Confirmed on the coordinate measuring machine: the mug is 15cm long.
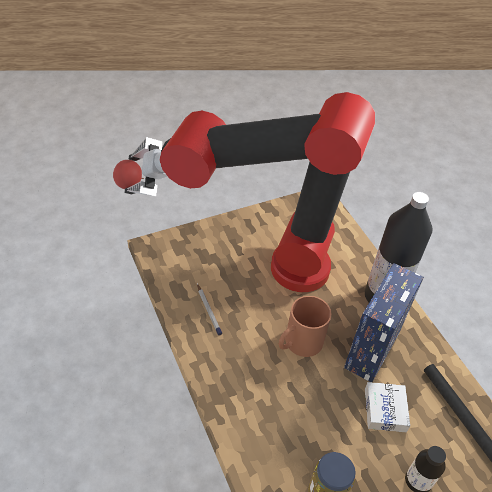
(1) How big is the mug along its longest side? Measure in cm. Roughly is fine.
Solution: 15
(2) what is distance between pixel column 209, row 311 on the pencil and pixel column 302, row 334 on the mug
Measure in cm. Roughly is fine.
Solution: 26
